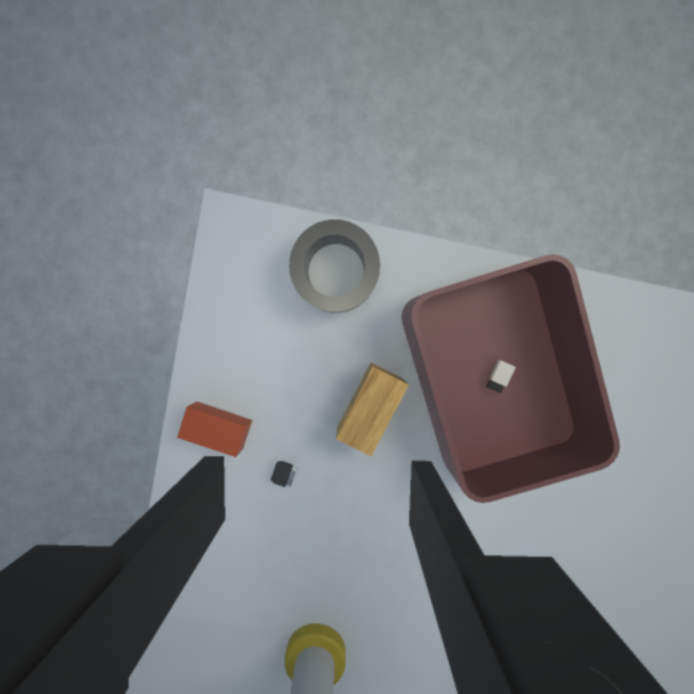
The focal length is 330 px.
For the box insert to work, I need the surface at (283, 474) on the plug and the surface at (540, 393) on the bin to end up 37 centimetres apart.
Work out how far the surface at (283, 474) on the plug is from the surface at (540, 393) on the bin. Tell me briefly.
Somewhere around 38.1 centimetres.
